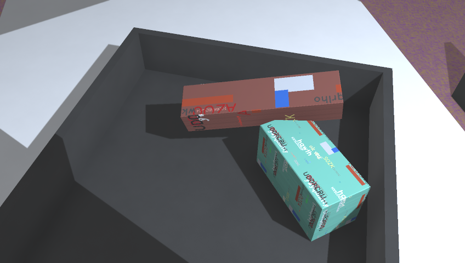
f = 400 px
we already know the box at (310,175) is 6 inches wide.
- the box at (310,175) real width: 6 inches
